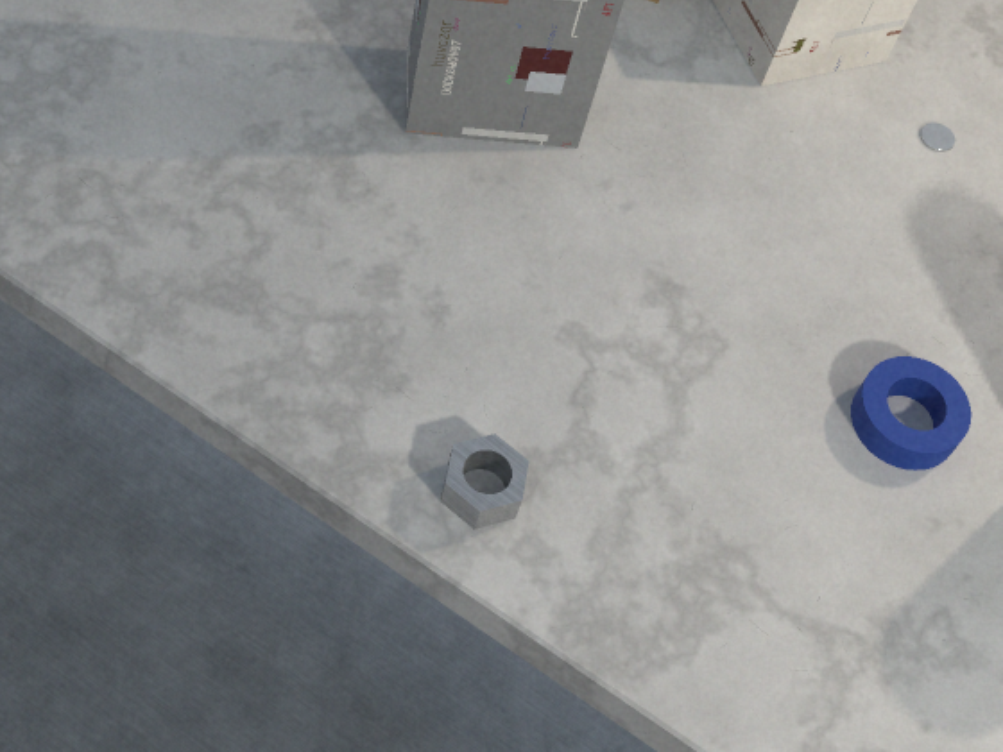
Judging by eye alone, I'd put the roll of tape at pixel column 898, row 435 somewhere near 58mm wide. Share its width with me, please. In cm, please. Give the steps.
Depth: about 90.0 cm
Opposite edges: (864, 382), (957, 444)
Size in pixels = sqrt((957 - 864)^2 + (444 - 382)^2) = 112 px
Focal length: about 1730 px
Real size = depth * size in pixels / focal length = 90.0 * 112 / 1730 = 5.8 cm
